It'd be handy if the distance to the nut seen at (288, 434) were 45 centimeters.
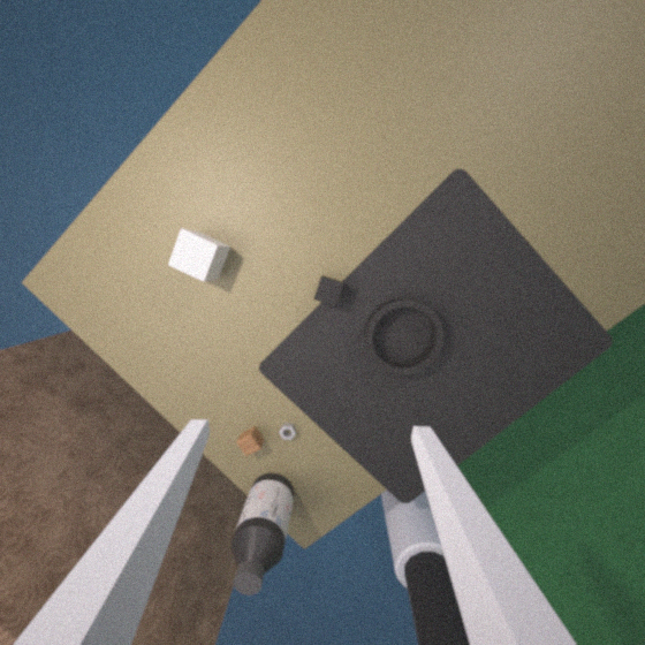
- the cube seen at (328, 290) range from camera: 36 centimeters.
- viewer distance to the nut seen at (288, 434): 43 centimeters.
